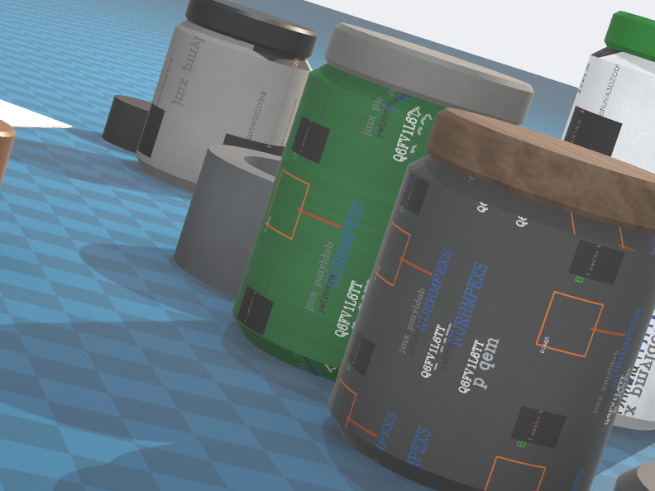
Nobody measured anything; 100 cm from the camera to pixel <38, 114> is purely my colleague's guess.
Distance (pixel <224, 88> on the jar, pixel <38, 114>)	15.9 cm.
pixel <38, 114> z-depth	105.9 cm.
